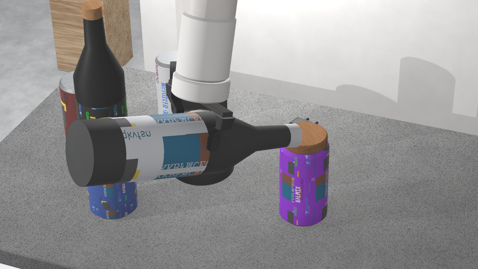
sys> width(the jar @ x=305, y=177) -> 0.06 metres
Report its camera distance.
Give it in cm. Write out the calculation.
Real size ≈ 6.0 cm (from the question)
Opposite edges: (279, 174), (328, 174)
Apparent size = 328 - 279 = 49 px
Focal length ≈ 1110 px
Distance = focal length * real size / apparent size = 1110 * 6.0 / 49 = 135.9 cm
